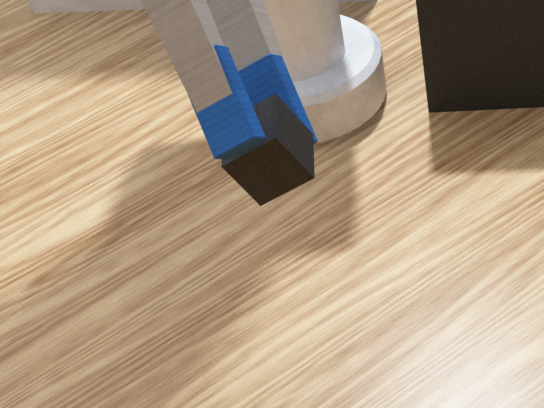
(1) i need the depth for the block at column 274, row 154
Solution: 54.3 cm
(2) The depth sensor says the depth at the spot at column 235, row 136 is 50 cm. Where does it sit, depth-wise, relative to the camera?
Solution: 50 cm
